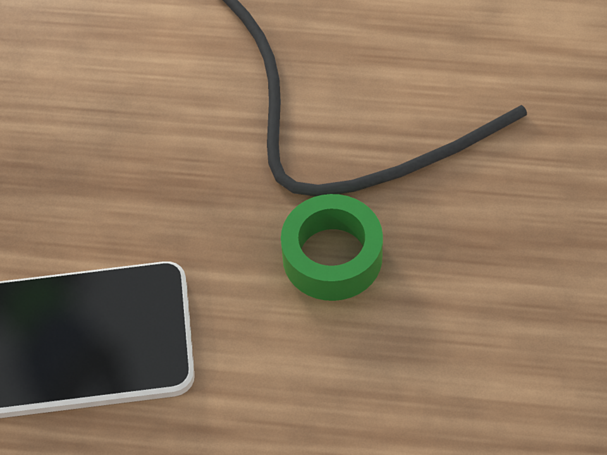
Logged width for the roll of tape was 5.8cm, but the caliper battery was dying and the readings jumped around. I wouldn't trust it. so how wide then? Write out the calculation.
Distance ≈ 64.9 cm
Edges: (281, 247), (382, 247)
Size in the image = 382 - 281 = 101 px
Focal length ≈ 1370 px
Real size = distance × size in the image / focal length = 64.9 × 101 / 1370 = 4.8 cm
